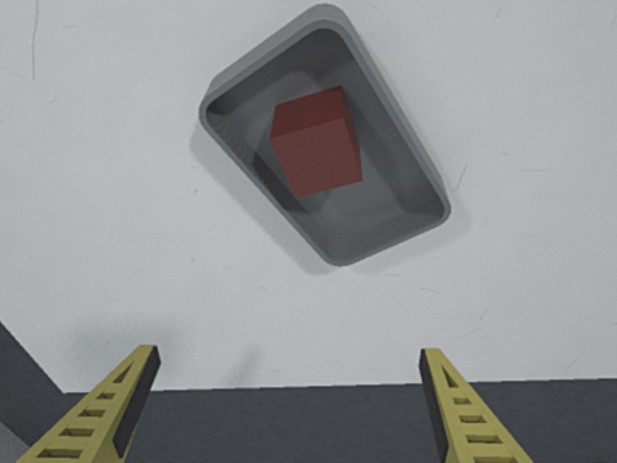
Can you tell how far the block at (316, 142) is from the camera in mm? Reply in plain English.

Maybe 187 mm.

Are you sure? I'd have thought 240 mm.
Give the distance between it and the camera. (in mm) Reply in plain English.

It's about 187 mm away.

